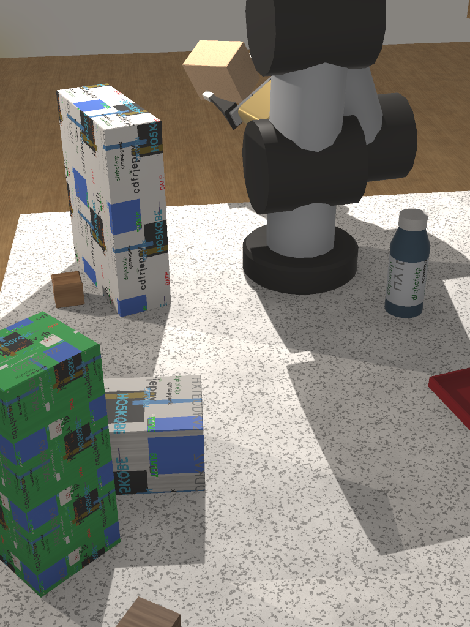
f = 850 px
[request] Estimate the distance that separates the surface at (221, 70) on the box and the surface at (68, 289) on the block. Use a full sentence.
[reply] A straight line from the surface at (221, 70) on the box to the surface at (68, 289) on the block would be 440 millimetres long.
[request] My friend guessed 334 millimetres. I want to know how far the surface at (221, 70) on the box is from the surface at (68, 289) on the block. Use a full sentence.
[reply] The segment joining the surface at (221, 70) on the box and the surface at (68, 289) on the block has a length of 440 millimetres.
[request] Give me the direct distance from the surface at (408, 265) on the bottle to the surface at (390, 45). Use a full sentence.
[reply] The distance from the surface at (408, 265) on the bottle to the surface at (390, 45) is 4528 millimetres.
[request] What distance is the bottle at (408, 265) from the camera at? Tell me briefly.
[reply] The bottle at (408, 265) sits 902 millimetres from the camera.
